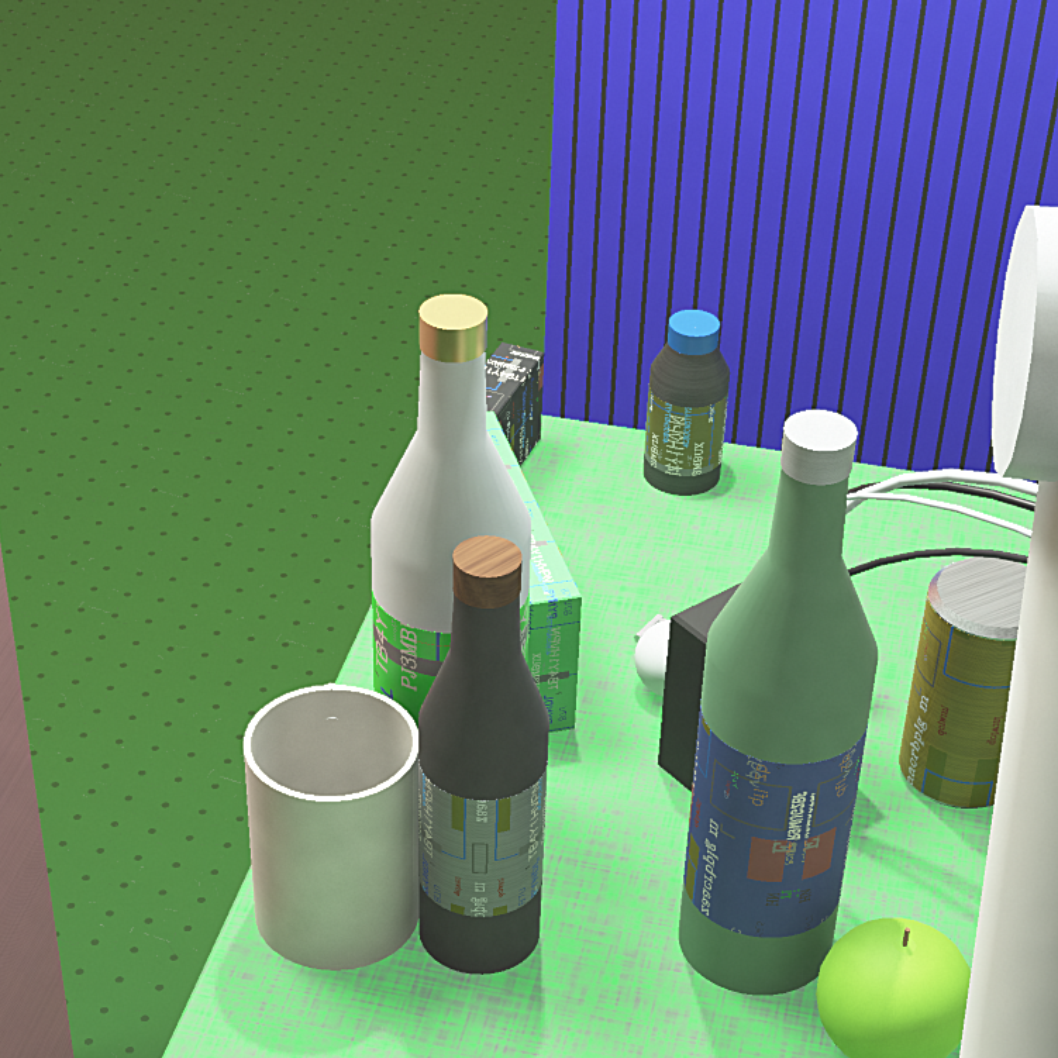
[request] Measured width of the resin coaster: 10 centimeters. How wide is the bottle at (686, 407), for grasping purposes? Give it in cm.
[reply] 4.6
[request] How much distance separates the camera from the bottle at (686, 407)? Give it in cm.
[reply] 142.3
